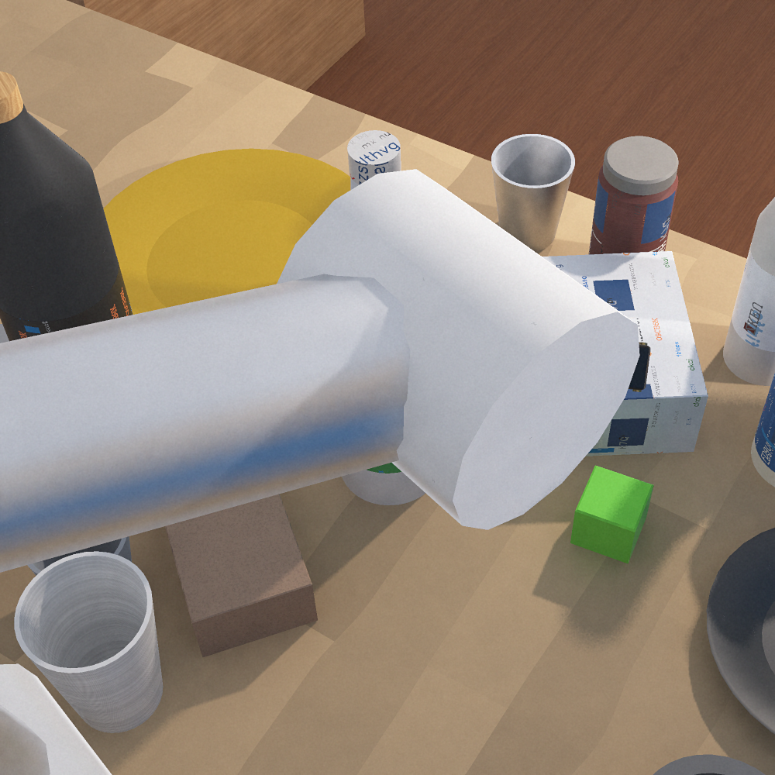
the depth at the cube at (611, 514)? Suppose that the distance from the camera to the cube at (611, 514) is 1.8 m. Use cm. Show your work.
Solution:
Distance from the camera = 180.0 cm (from the question)
No estimate is needed, so the answer is 180.0 cm.
